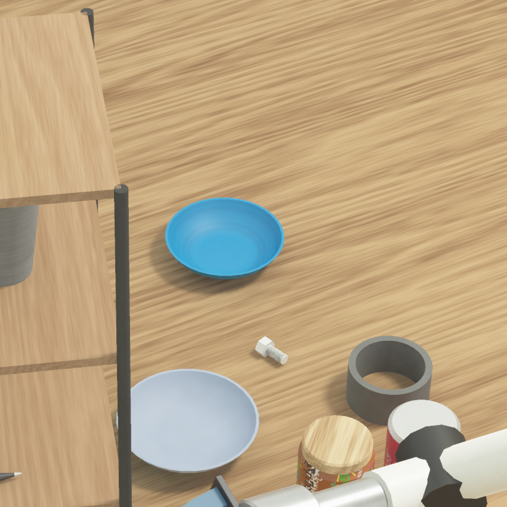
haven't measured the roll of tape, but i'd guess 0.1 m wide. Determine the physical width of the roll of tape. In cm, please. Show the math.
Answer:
Depth: about 240.3 cm
Opposite edges: (347, 376), (429, 385)
Span in the image = sqrt((429 - 347)^2 + (385 - 376)^2) = 82 px
Focal length: about 2230 px
Actual span = depth * span in the image / focal length = 240.3 * 82 / 2230 = 8.8 cm
